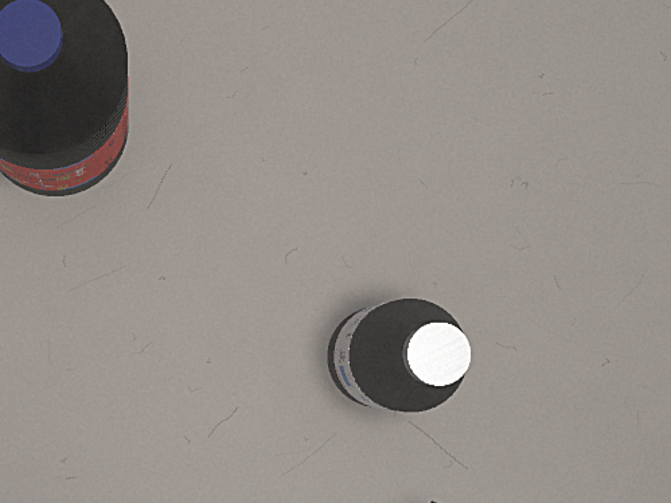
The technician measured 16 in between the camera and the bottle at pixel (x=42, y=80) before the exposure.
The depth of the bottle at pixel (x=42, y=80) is 16 in.
